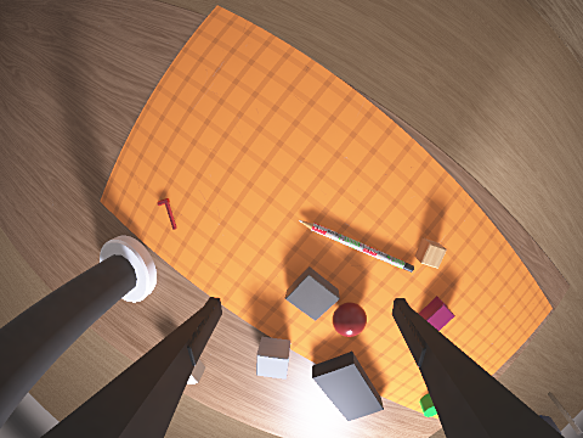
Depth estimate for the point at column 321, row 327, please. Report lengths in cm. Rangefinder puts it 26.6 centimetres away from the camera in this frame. 26.6 centimetres.
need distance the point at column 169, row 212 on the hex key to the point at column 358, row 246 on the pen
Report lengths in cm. 18.5 centimetres.
